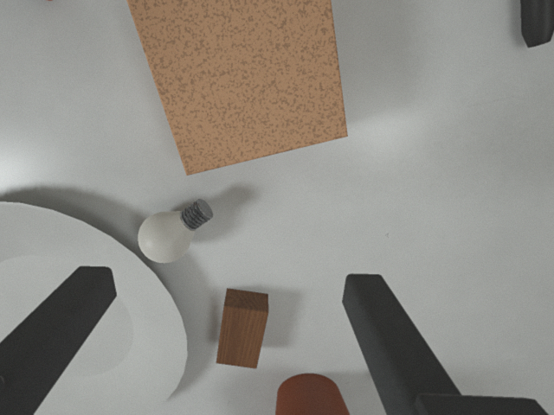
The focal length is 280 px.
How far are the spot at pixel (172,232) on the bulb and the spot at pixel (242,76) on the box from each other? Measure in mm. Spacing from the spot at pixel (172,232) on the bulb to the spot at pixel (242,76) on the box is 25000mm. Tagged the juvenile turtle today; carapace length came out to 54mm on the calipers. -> About 88mm, going by the photo. Is 25000mm a typo?
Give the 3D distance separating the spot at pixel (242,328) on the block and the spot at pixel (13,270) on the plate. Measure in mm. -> Around 165mm.
